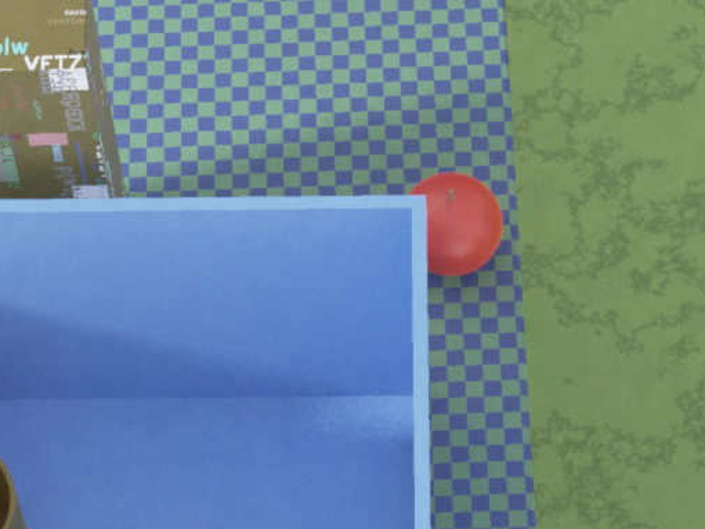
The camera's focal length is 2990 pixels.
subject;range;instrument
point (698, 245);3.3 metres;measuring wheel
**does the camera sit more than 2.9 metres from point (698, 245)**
Yes.

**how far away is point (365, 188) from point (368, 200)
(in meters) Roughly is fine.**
0.3

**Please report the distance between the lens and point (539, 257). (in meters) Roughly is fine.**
3.3

